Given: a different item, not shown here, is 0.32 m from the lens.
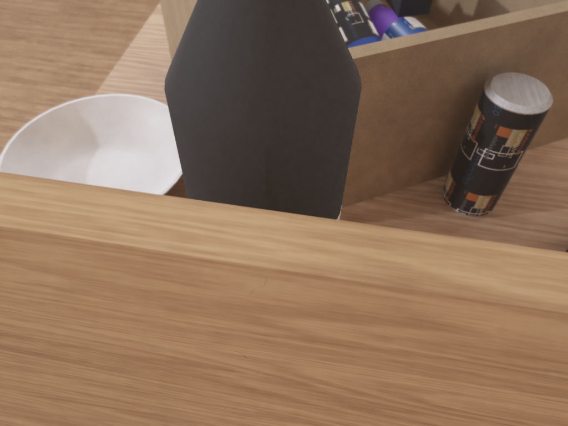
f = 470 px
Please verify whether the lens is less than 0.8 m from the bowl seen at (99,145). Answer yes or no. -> yes
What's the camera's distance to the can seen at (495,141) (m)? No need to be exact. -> 0.39 m from the camera.
